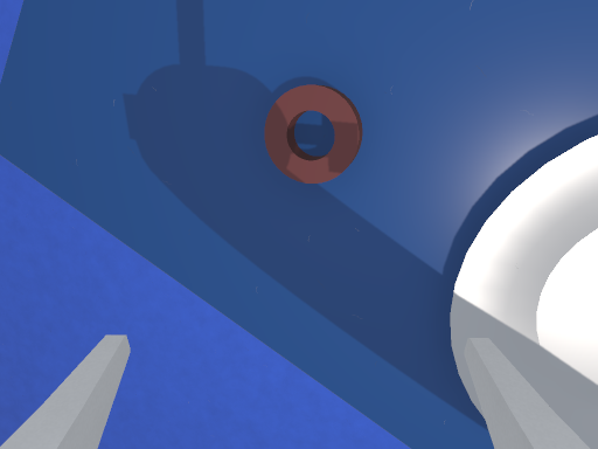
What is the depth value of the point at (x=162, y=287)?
approx. 1.394 m

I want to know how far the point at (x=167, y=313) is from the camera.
approx. 1.421 m

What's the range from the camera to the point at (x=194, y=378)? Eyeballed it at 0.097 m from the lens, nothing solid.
approx. 1.474 m

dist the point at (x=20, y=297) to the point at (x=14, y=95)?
approx. 1.496 m

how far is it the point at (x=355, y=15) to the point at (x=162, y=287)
approx. 1.265 m

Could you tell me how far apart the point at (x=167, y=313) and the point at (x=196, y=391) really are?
approx. 0.299 m

